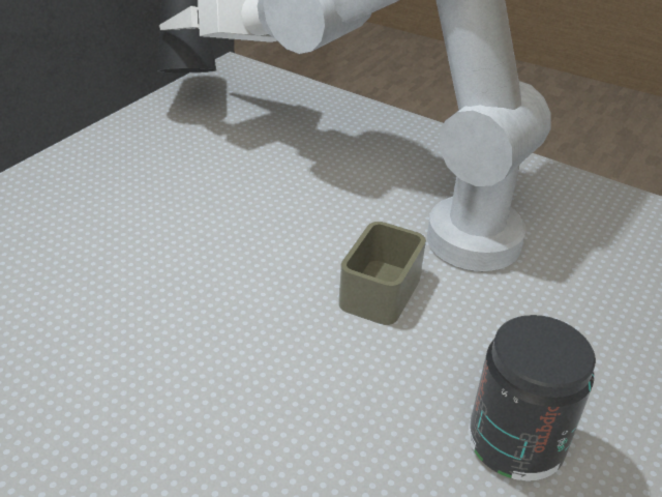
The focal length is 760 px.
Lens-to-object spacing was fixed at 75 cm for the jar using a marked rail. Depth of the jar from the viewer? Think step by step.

Distance from the camera ≈ 75.0 cm (from the question)
Answer: 75.0 cm
